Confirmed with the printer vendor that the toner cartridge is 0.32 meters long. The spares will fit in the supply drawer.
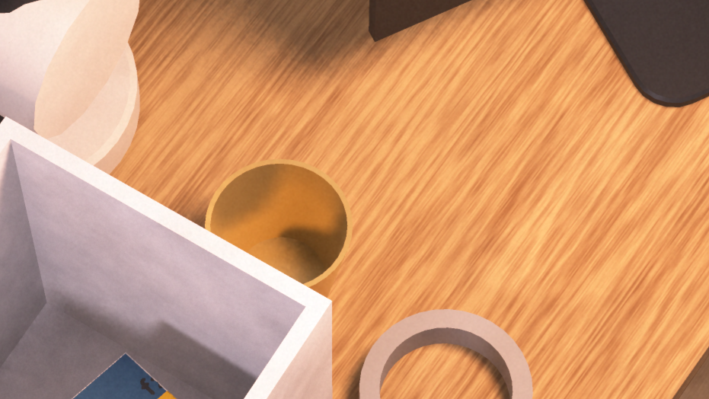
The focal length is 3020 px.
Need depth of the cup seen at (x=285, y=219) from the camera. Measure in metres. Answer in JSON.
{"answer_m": 1.77}
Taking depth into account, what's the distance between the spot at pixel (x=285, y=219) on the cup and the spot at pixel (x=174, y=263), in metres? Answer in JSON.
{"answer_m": 0.19}
